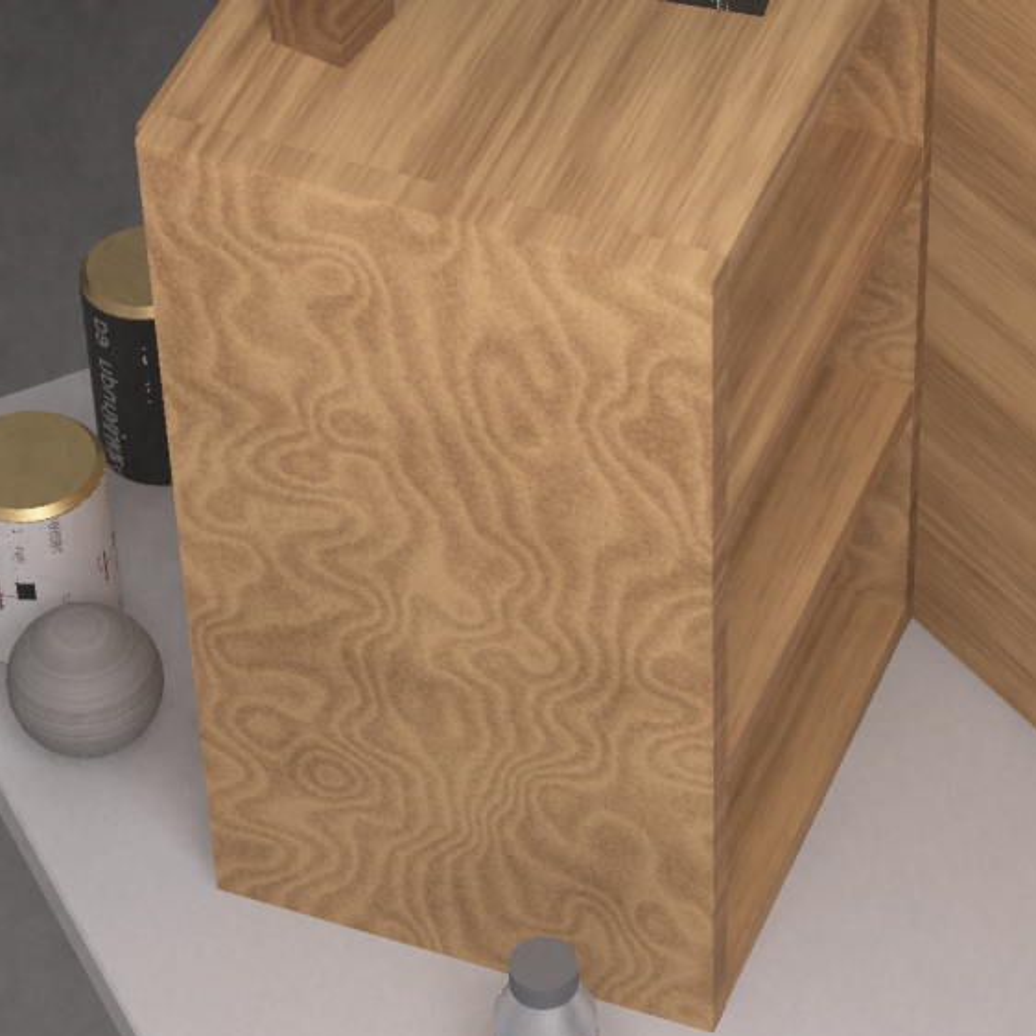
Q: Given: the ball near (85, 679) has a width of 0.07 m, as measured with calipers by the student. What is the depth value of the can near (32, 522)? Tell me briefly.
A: That's 2.34 m.
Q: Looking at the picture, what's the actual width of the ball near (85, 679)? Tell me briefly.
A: The answer is 0.07 m.
